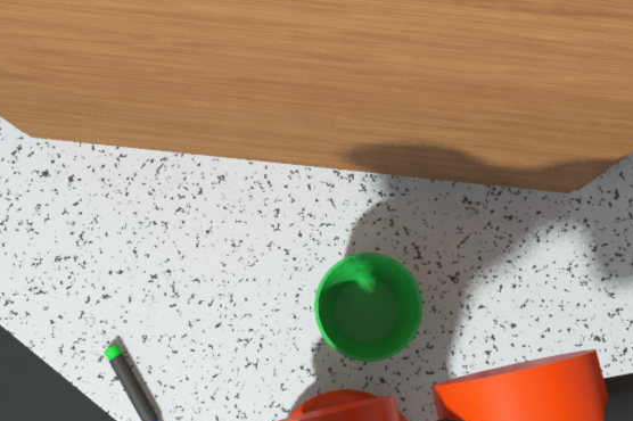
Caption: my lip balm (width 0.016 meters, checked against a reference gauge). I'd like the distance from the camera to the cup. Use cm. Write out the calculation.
True size ≈ 8.7 cm
Edges: (314, 307), (421, 307)
Size in the image = 421 - 314 = 107 px
Focal length ≈ 1070 px
Distance from the camera = focal length · true size / size in the image = 1070 · 8.7 / 107 = 87.0 cm
